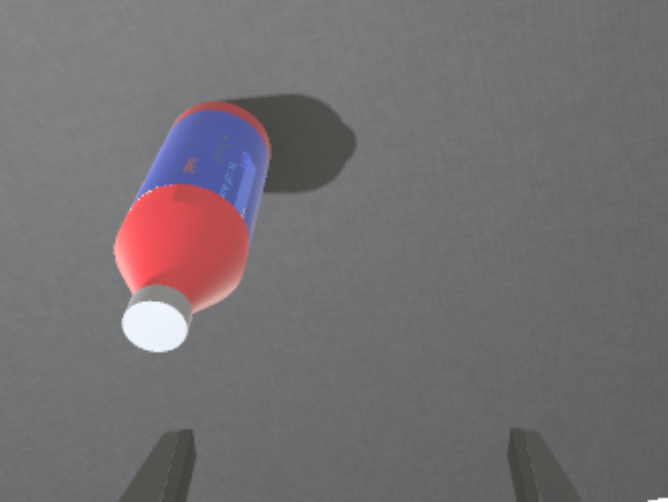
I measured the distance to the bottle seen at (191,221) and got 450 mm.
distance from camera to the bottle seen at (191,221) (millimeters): 450
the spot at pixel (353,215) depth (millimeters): 628
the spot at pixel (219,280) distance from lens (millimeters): 457
